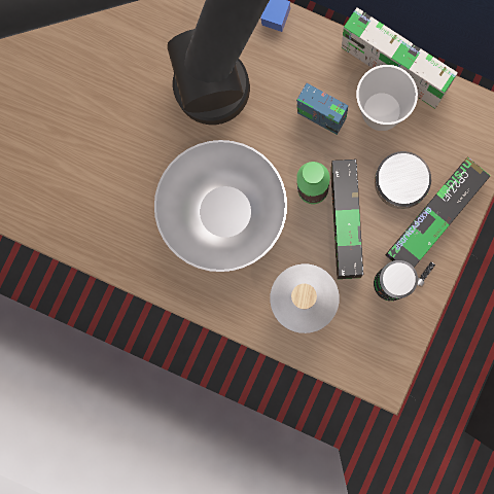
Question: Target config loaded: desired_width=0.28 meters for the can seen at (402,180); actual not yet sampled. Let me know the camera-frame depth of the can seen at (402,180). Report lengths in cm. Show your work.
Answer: Real span ≈ 8.4 cm
Opposite edges: (375, 180), (430, 180)
Span in pixels = 430 - 375 = 55 px
Focal length ≈ 880 px
Distance from the camera = focal length * real span / span in pixels = 880 * 8.4 / 55 = 134.4 cm
